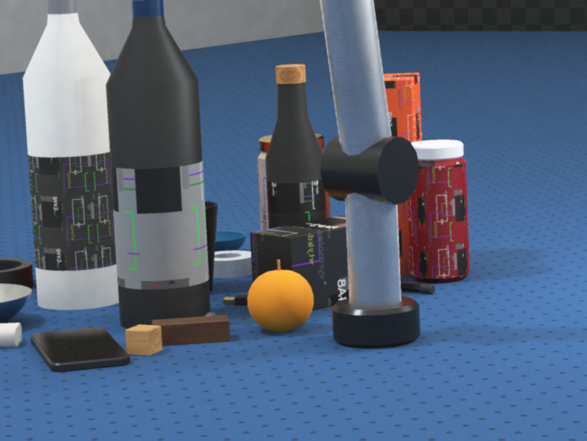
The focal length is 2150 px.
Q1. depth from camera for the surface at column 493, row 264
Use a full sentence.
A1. The z-distance from the camera to the surface at column 493, row 264 is 2.31 metres.

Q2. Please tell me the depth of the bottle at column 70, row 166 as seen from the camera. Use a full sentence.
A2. The bottle at column 70, row 166 is at a depth of 2.14 metres.

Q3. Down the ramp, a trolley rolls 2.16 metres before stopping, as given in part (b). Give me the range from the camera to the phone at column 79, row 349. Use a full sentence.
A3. Seen from the camera, the phone at column 79, row 349 lies at a depth of 1.93 metres.

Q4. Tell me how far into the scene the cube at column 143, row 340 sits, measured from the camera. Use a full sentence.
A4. Along the camera's viewing axis, the cube at column 143, row 340 is 1.93 metres out.

